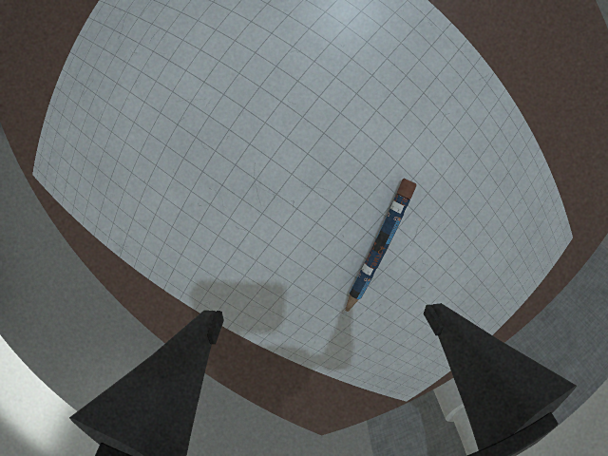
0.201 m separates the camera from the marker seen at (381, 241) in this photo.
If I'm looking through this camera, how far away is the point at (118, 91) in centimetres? approx. 15.7 cm
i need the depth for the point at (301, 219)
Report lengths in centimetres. approx. 20.5 cm
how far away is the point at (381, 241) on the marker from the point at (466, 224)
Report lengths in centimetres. approx. 9.4 cm
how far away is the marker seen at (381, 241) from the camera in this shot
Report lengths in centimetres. 20.1 cm
